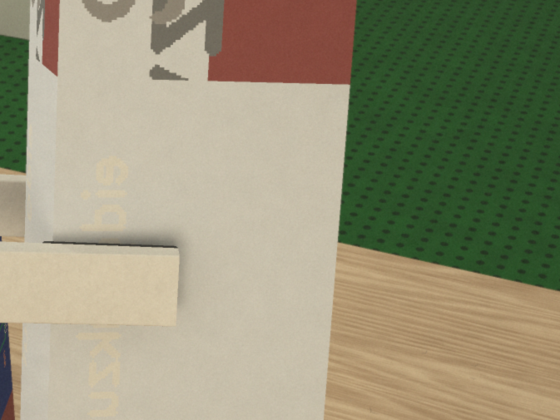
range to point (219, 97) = 0.194 m
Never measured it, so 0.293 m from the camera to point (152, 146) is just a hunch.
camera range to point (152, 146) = 0.193 m
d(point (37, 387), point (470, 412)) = 0.373 m
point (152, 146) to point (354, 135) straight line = 2.426 m
